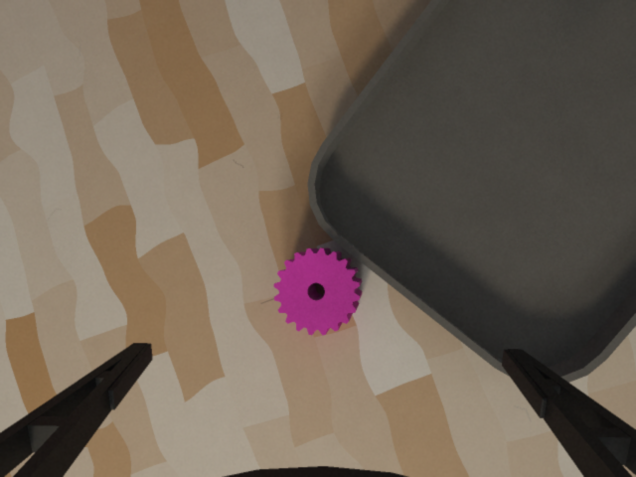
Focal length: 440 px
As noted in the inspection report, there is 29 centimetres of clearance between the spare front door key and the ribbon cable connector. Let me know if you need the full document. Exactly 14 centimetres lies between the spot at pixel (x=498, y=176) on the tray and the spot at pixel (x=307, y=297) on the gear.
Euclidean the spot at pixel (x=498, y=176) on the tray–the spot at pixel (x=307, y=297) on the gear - 14 centimetres
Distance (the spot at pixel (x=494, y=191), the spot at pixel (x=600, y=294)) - 8.7 centimetres
